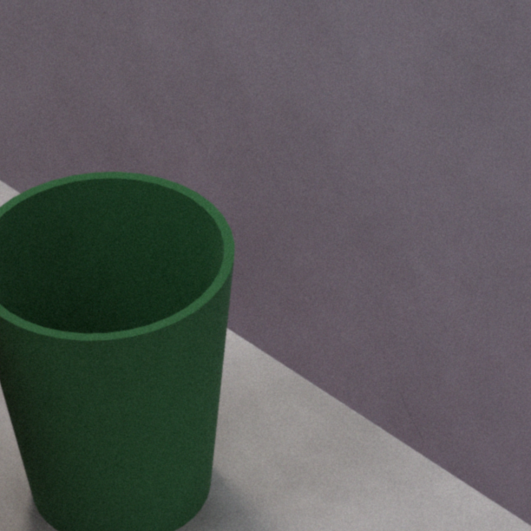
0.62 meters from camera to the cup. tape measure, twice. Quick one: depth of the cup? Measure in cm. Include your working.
Distance from the camera = 62.0 cm, as given
Answer: 62.0 cm
